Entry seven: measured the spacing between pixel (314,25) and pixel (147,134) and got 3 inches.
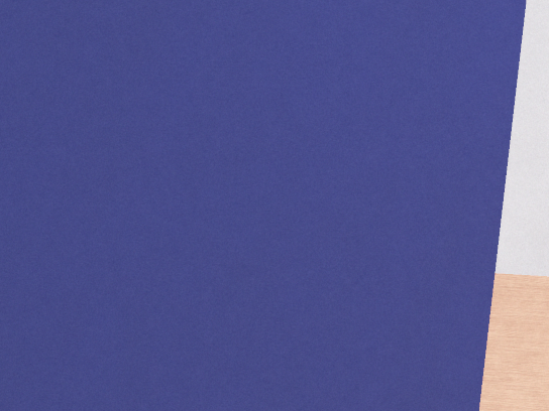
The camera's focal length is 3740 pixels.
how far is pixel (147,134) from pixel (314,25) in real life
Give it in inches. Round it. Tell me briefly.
Going straight from pixel (314,25) to pixel (147,134) covers 3 inches.

